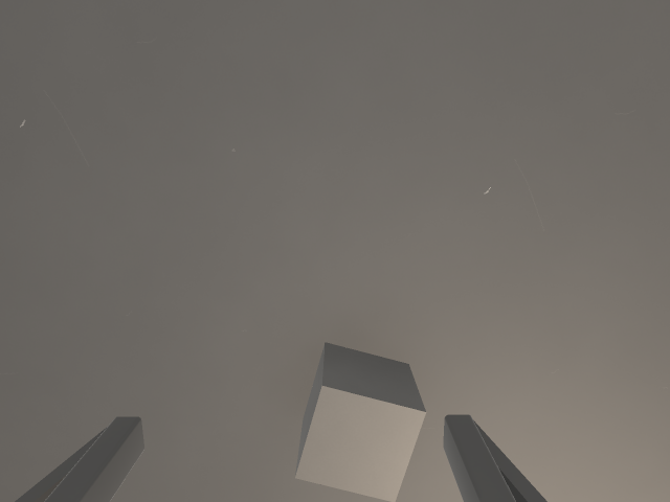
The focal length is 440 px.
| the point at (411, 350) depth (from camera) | 0.213 m |
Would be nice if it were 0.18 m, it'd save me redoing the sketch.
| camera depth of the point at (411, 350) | 0.213 m |
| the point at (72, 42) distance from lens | 0.186 m |
